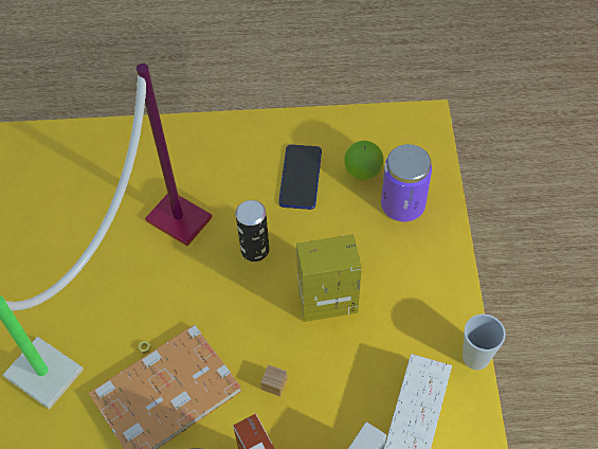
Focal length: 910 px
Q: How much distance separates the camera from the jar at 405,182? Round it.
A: 5 feet
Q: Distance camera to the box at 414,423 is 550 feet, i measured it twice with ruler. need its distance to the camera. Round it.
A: That 550 feet doesn't fit this picture. I'd estimate 5 feet.
